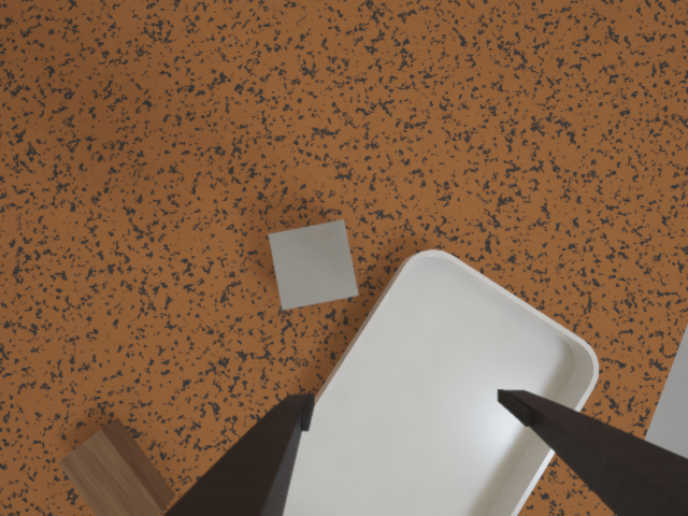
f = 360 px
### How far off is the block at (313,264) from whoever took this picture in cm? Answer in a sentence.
Relative to the camera, the block at (313,264) sits at a depth of 22 centimetres.

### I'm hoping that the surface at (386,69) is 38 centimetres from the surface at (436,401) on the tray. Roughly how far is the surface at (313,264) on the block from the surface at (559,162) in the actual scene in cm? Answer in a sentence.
The segment joining the surface at (313,264) on the block and the surface at (559,162) has a length of 20 centimetres.

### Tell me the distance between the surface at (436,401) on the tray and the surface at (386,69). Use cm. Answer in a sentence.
The segment joining the surface at (436,401) on the tray and the surface at (386,69) has a length of 25 centimetres.

